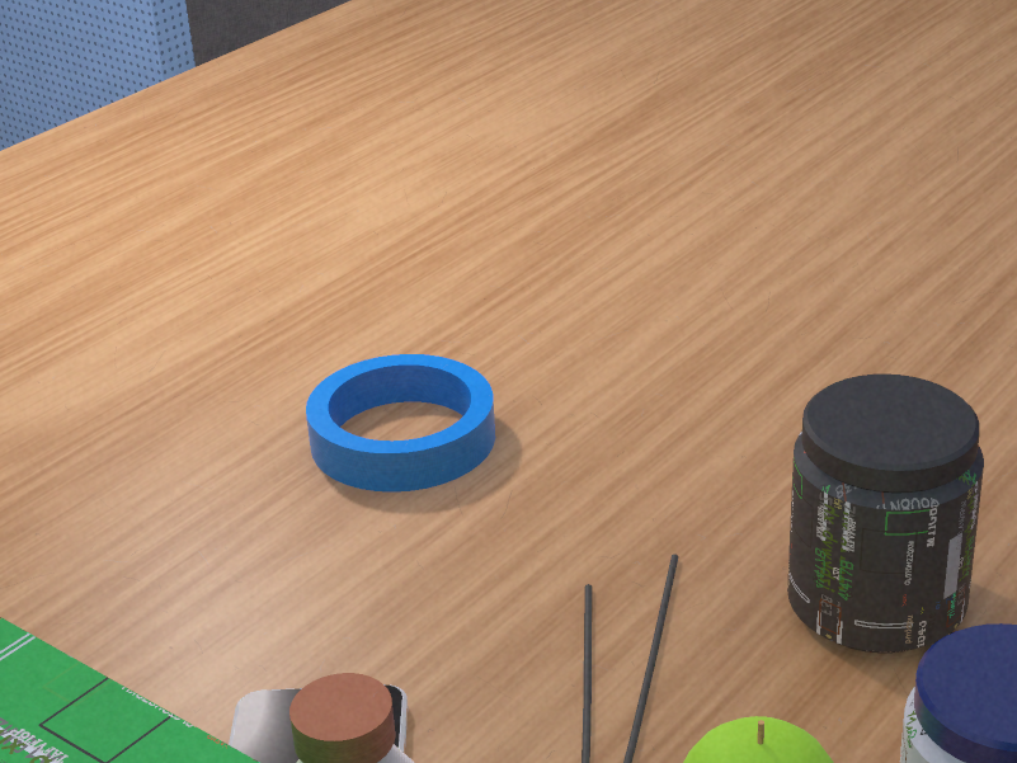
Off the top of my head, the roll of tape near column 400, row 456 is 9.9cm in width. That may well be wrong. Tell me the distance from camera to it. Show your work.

Physical size ≈ 9.6 cm
Endpoints: (308, 430), (493, 415)
Size in the image = √((493 − 308)² + (430 − 415)²) = 186 px
Focal length ≈ 1840 px
Distance = focal length × physical size ÷ size in the image = 1840 × 9.6 ÷ 186 = 95.0 cm
